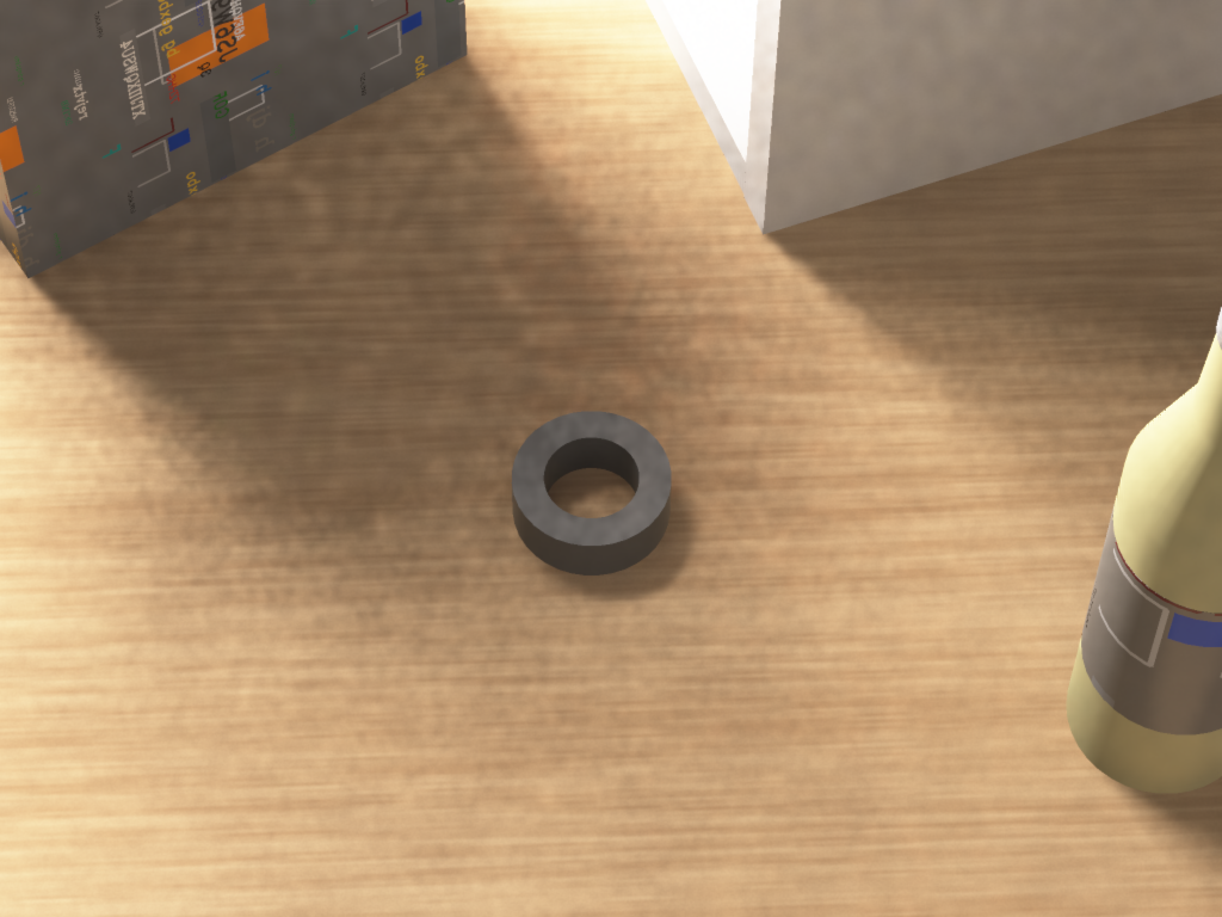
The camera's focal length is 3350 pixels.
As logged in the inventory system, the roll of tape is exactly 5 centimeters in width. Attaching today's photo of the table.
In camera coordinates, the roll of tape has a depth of 108 centimeters.
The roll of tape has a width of 5 centimeters.
